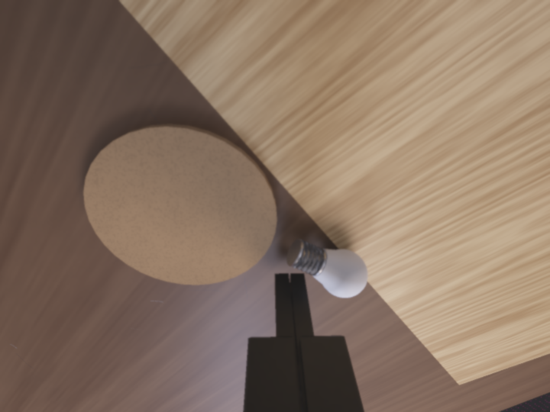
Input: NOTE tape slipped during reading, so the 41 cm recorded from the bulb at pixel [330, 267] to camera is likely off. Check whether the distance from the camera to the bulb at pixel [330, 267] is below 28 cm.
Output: yes
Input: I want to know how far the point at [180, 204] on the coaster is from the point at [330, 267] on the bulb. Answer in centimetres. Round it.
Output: That's roughly 7 cm.
